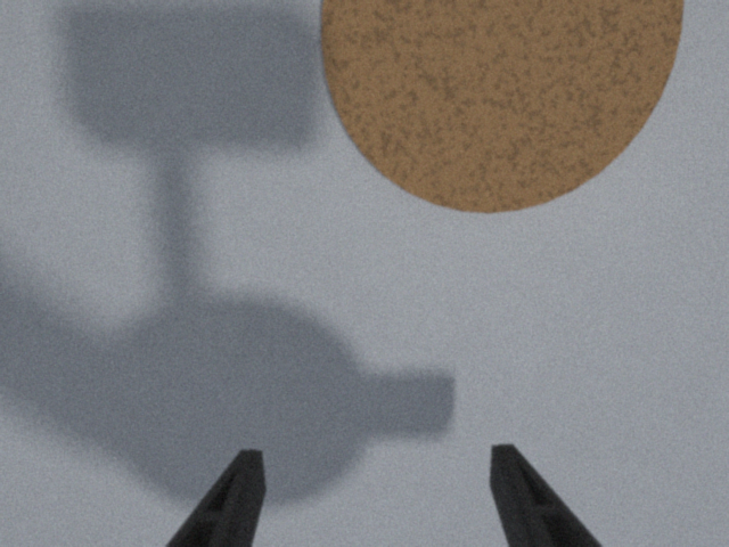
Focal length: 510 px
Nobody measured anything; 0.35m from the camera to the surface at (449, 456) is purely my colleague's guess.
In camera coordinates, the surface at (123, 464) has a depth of 0.187m.
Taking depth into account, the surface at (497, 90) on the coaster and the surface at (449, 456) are 0.123m apart.
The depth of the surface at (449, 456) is 0.183m.
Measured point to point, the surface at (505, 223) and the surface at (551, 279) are 0.024m apart.
